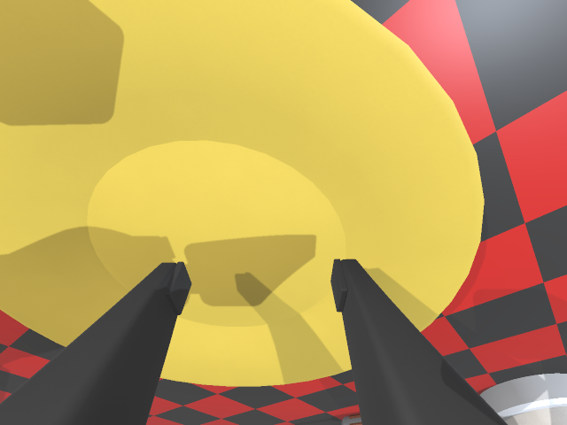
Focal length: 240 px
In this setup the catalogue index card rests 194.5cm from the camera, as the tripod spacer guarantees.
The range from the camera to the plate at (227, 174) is 9.7cm.
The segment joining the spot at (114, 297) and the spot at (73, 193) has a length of 7cm.
